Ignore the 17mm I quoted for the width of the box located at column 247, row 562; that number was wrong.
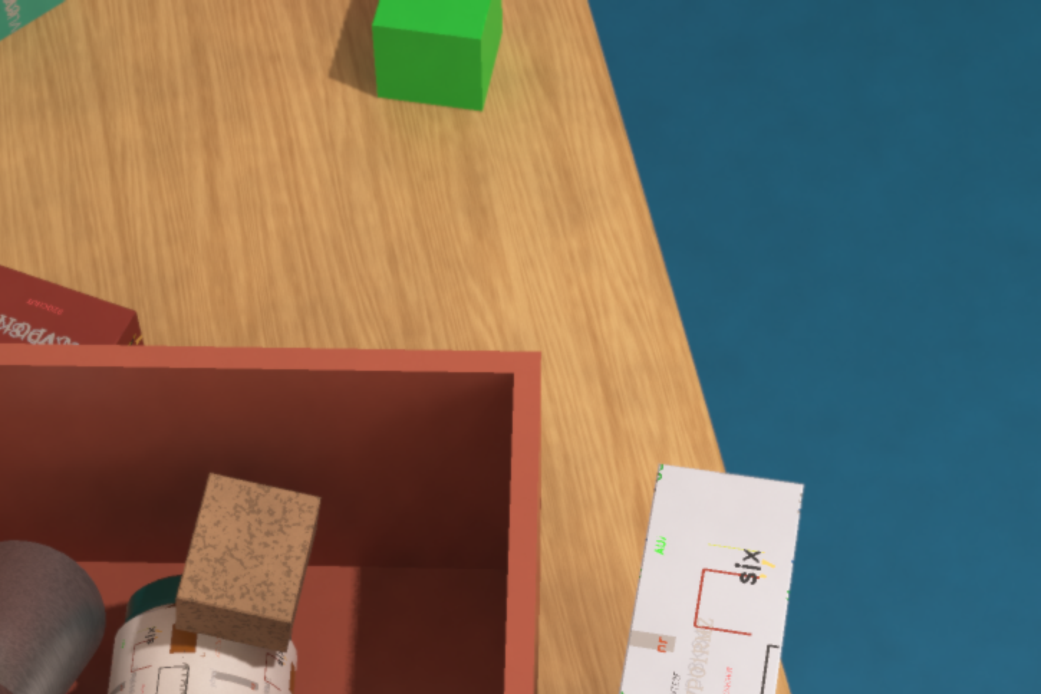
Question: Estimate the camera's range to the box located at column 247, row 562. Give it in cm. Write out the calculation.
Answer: Actual size ≈ 5.0 cm
Opposite edges: (190, 549), (304, 576)
Size in pixels = √((304 - 190)² + (576 - 549)²) = 117 px
Focal length ≈ 2490 px
Depth = focal length · actual size / size in pixels = 2490 · 5.0 / 117 = 106.4 cm
